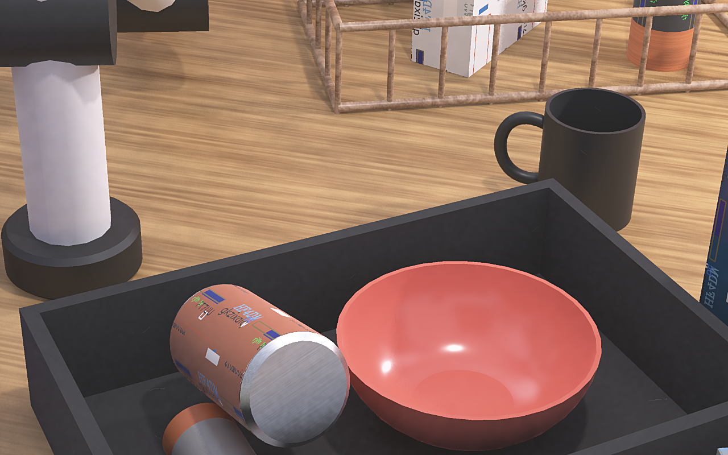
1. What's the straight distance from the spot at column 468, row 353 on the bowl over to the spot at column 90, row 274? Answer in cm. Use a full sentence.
Between the spot at column 468, row 353 on the bowl and the spot at column 90, row 274, the distance is 26 cm.
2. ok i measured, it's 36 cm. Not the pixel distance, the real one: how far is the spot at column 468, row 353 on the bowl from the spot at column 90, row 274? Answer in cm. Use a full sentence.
The vector from the spot at column 468, row 353 on the bowl to the spot at column 90, row 274 has a length of 36 cm.
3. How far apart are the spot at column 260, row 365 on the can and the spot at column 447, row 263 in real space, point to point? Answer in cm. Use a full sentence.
A string stretched from the spot at column 260, row 365 on the can to the spot at column 447, row 263 would measure 29 cm.
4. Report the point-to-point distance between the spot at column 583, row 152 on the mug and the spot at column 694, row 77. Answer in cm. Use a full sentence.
The direct distance between the spot at column 583, row 152 on the mug and the spot at column 694, row 77 works out to 43 cm.
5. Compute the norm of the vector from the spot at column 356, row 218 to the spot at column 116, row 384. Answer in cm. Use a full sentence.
Going straight from the spot at column 356, row 218 to the spot at column 116, row 384 covers 36 cm.
